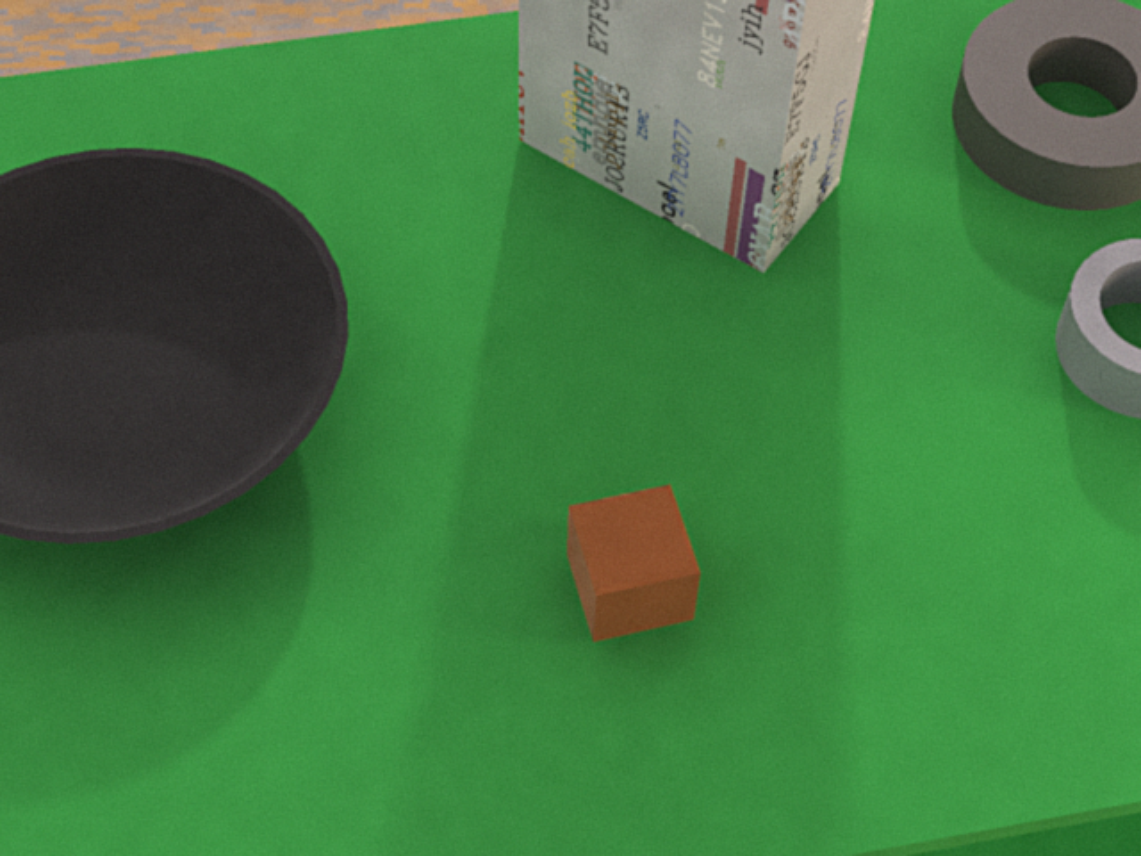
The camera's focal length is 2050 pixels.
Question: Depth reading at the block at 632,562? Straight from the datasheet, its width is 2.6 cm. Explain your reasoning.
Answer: Physical size = 2.6 cm, as given
Endpoints: (575, 575), (690, 549)
Size in pixels = sqrt((690 - 575)**2 + (575 - 549)**2) = 118 px
Depth = focal length * physical size / size in pixels = 2050 * 2.6 / 118 = 45.2 cm
